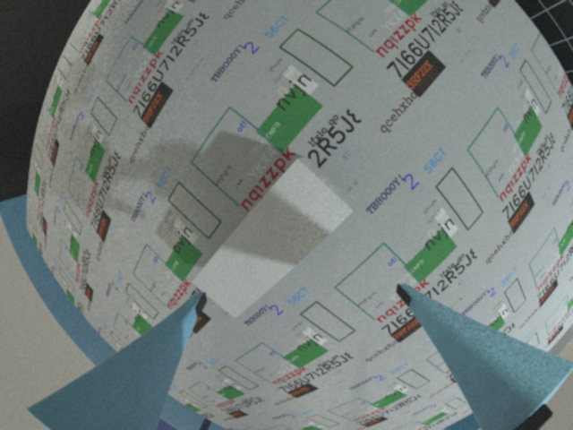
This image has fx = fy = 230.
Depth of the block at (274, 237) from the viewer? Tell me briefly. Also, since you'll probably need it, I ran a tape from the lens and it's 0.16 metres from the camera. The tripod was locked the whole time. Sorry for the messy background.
The scene depth at the block at (274, 237) is 0.16 metres.
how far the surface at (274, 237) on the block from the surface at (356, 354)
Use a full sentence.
Measured point to point, the surface at (274, 237) on the block and the surface at (356, 354) are 0.22 metres apart.
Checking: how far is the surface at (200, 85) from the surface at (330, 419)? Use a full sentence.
As the crow flies, the surface at (200, 85) to the surface at (330, 419) is 0.568 metres.
